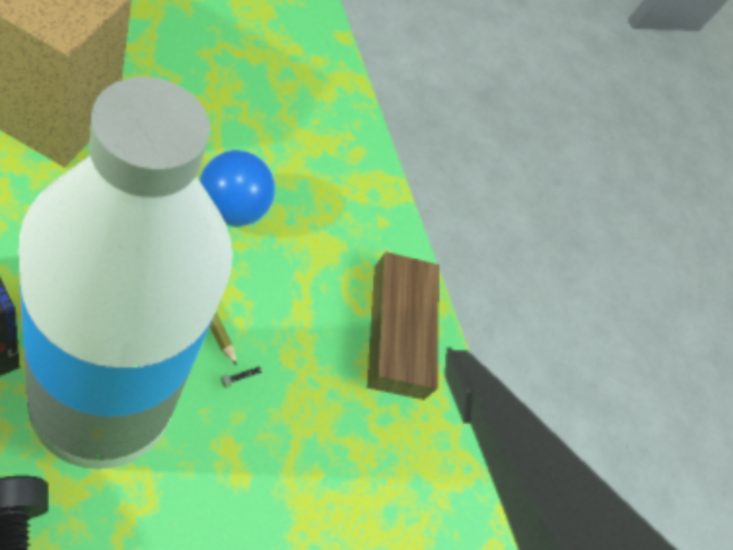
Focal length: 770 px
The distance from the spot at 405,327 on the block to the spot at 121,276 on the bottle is 8.9 inches.
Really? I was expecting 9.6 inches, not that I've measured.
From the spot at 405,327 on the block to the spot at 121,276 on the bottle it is 8.9 inches.
